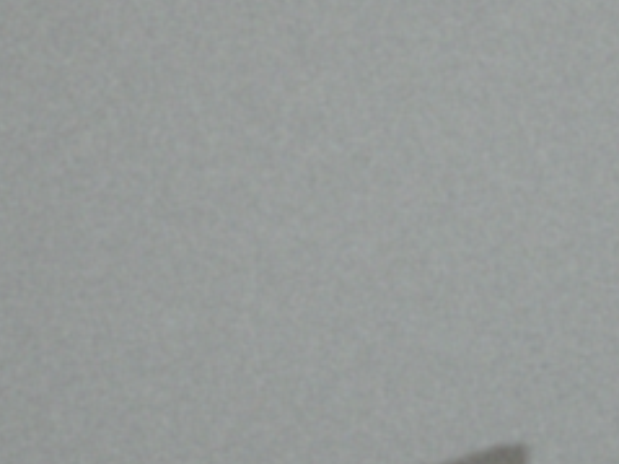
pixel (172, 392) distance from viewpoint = 5.6 in
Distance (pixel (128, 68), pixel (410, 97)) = 1.5 in
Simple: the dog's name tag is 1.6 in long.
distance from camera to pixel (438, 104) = 5 in
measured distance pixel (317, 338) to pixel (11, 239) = 1.8 in
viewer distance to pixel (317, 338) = 5.5 in
